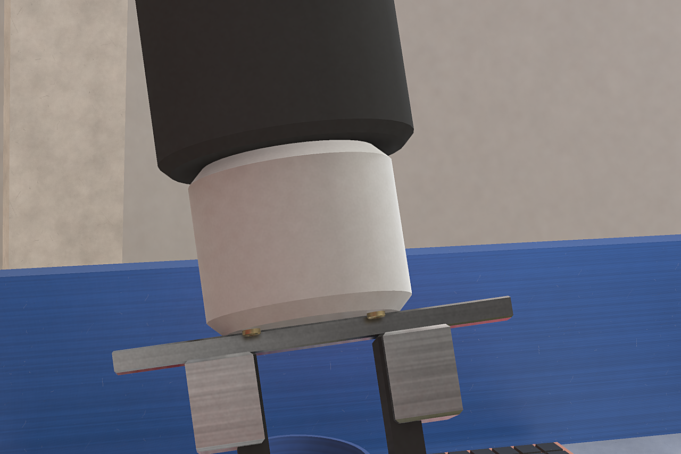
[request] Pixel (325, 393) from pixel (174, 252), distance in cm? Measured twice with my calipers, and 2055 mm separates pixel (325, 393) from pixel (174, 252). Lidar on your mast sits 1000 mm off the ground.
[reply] 205.5
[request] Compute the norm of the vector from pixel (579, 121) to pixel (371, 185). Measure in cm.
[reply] 234.3
